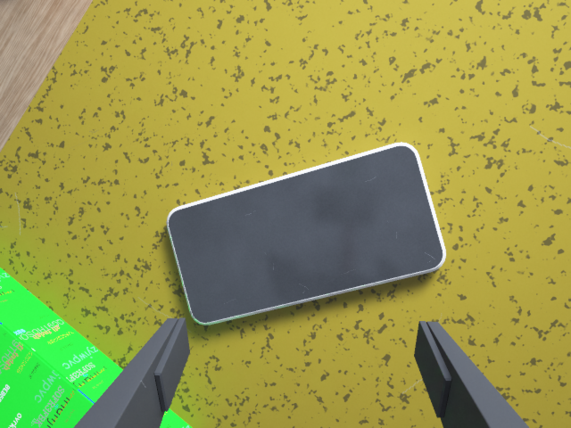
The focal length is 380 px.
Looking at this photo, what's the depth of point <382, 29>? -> approximately 213 mm
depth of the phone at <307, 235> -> approximately 214 mm
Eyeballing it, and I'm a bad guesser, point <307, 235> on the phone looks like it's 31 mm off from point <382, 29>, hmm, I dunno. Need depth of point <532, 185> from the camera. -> approximately 204 mm
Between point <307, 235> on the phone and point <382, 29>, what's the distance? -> approximately 122 mm
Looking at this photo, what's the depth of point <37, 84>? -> approximately 1176 mm
